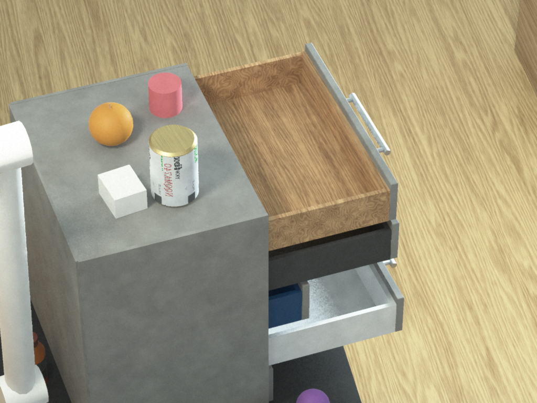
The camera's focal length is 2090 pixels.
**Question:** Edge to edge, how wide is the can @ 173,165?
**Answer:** About 0.07m

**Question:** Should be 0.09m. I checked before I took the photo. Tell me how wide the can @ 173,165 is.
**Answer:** 0.09m

